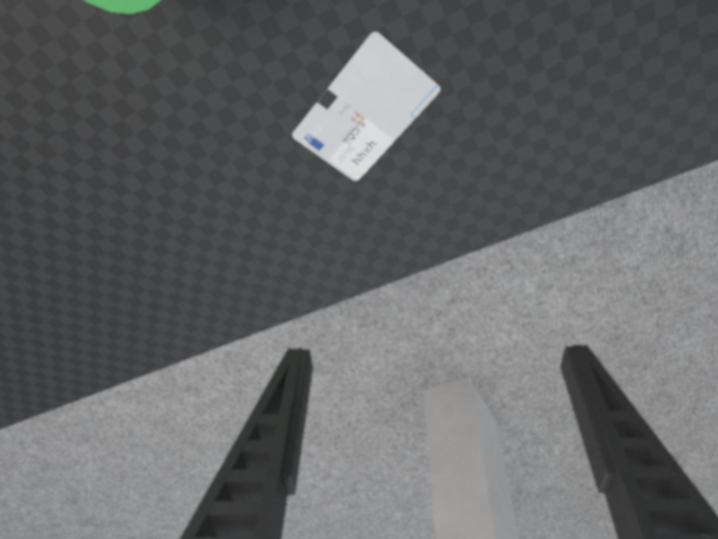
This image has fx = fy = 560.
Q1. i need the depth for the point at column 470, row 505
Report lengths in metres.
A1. 1.383 m

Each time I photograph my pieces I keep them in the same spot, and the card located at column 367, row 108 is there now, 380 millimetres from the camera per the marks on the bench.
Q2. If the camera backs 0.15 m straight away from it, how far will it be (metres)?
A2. 0.53 m

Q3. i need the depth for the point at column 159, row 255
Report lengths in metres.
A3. 0.468 m

